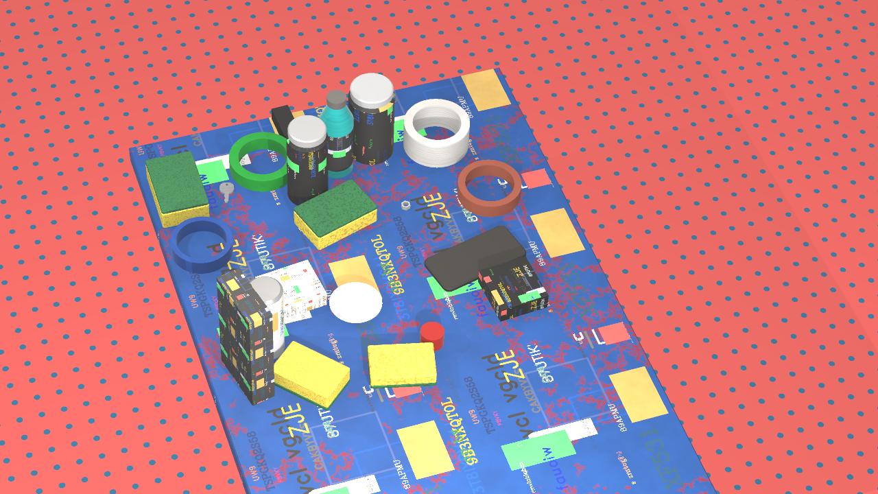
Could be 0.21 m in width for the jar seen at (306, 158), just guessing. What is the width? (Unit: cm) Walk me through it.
Distance ≈ 332.7 cm
Edges: (287, 160), (327, 160)
Size in pixels = 327 - 287 = 40 px
Focal length ≈ 2220 px
True size = distance * size in pixels / focal length = 332.7 * 40 / 2220 = 6.0 cm
